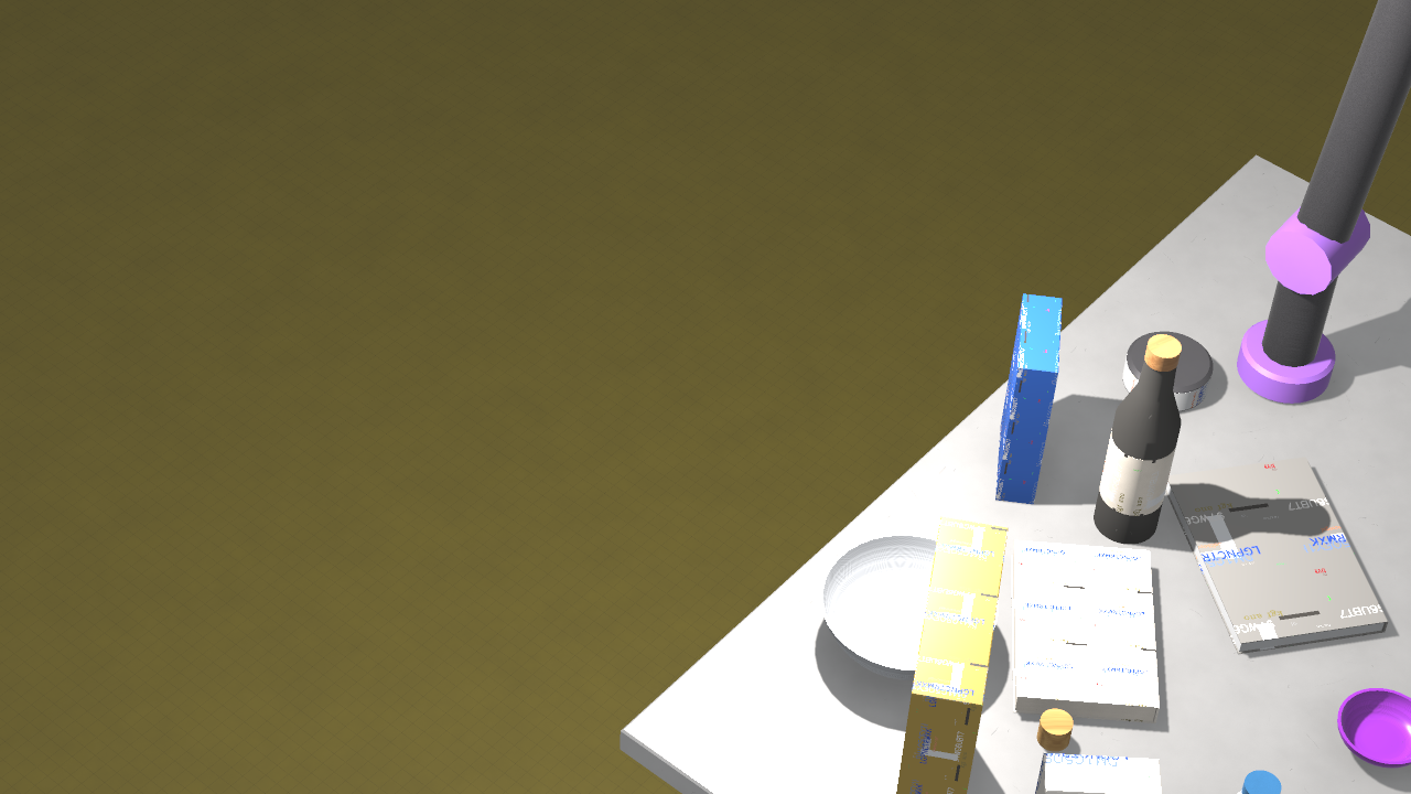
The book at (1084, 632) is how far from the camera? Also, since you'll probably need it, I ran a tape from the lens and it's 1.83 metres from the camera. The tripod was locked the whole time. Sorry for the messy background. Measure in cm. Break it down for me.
Depth ≈ 183.0 cm (from the question)
Answer: 183.0 cm
